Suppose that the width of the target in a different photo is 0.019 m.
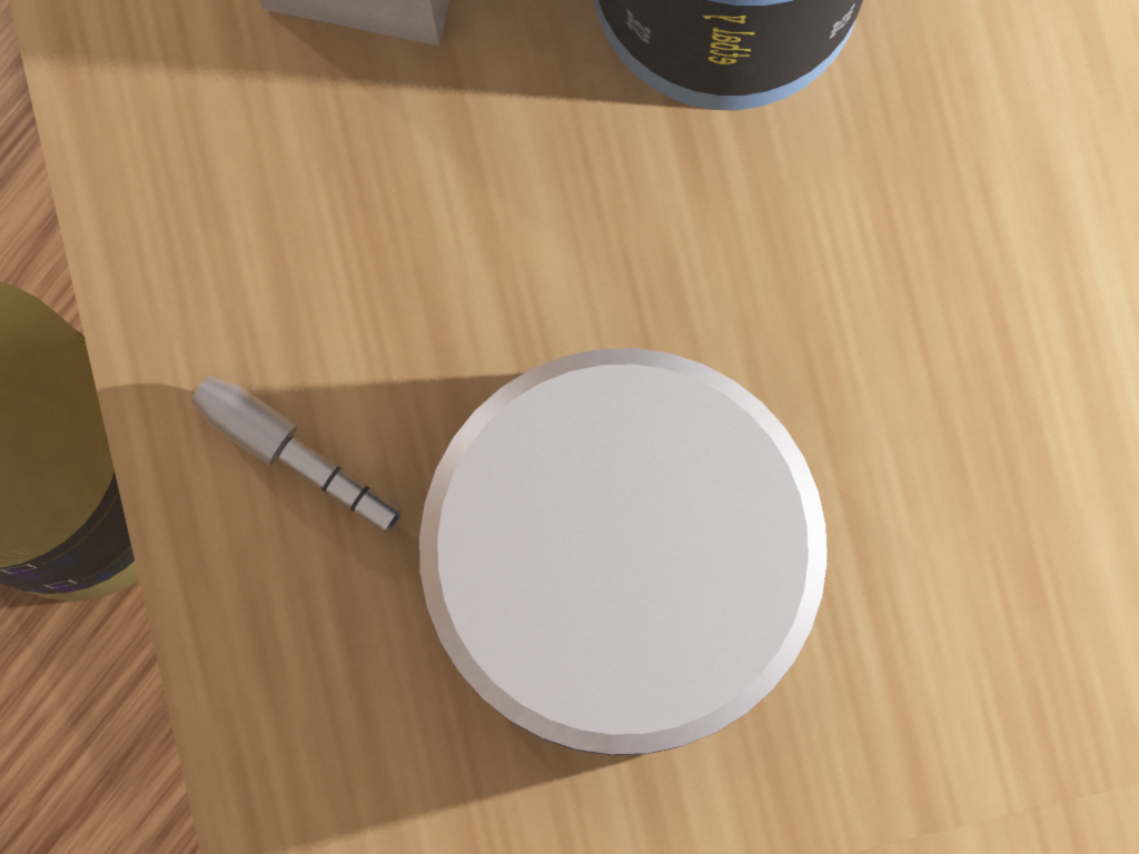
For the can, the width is 0.084 m.
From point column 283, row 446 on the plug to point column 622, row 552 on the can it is 0.082 m.
